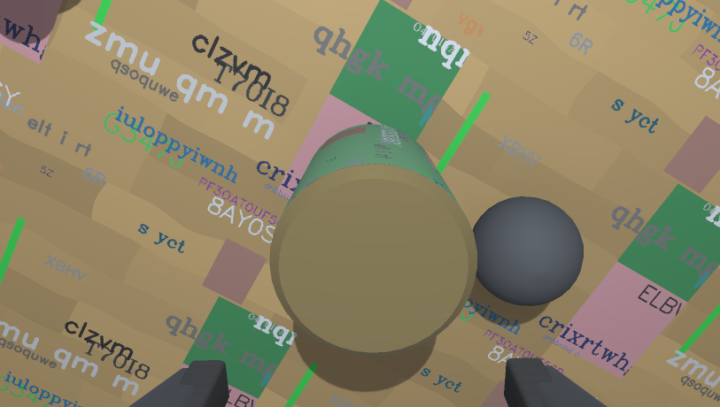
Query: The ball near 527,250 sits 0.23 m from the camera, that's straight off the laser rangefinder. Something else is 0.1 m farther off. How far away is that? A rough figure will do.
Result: 0.33 m
